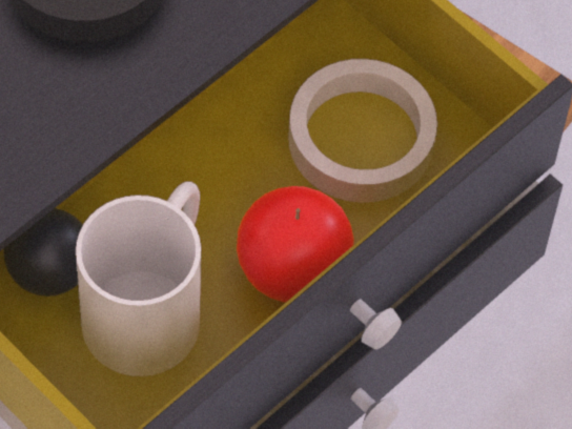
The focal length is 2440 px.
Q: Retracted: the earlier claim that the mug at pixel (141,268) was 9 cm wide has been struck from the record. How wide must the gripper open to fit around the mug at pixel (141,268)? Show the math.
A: Distance from the camera ≈ 148.0 cm
Opposite edges: (77, 280), (200, 278)
Apparent size = √((200 − 77)² + (280 − 278)²) = 123 px
Actual size = distance from the camera × apparent size ÷ focal length = 148.0 × 123 ÷ 2440 = 7.5 cm
